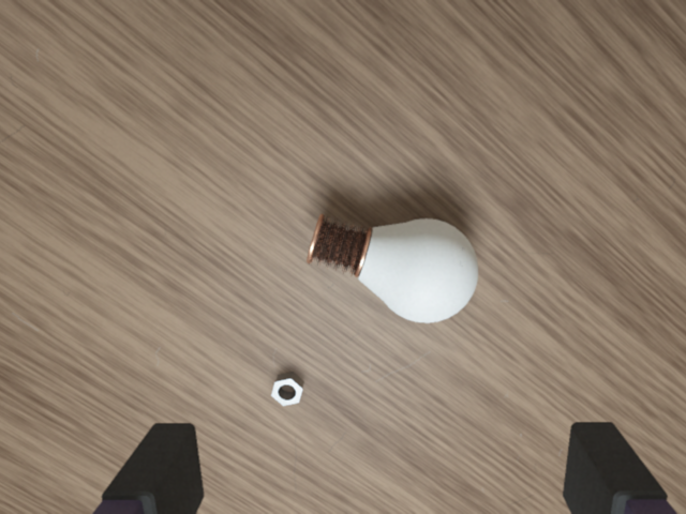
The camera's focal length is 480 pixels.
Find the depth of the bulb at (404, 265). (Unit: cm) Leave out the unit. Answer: 21.3
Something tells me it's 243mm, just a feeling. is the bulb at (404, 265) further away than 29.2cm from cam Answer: no
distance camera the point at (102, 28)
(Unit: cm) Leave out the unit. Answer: 23.5
